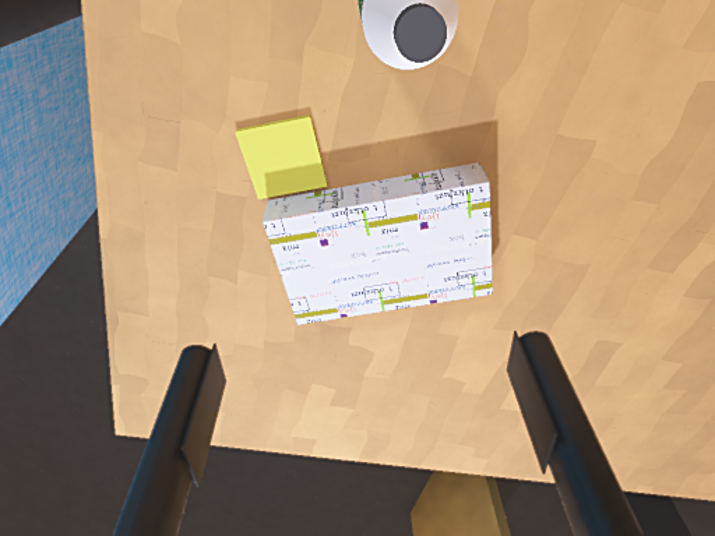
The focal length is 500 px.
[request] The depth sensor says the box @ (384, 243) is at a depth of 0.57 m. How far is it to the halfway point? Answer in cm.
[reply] It works out to 28.5 cm.
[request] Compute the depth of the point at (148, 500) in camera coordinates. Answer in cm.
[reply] Along the camera's viewing axis, the point at (148, 500) is 10.6 cm out.
